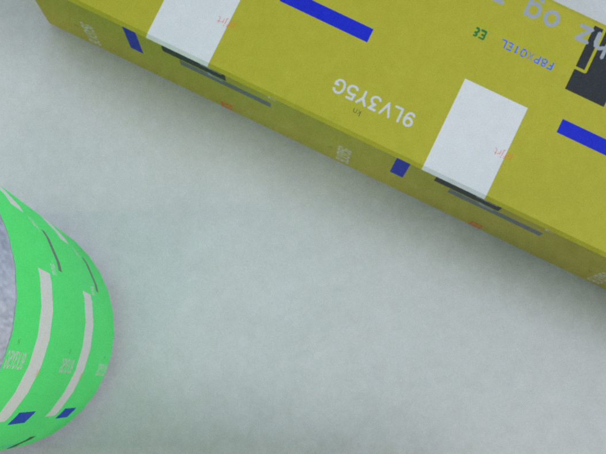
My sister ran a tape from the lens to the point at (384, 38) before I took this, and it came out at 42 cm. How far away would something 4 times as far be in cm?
168 cm
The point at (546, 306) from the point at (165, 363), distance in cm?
12.2 cm
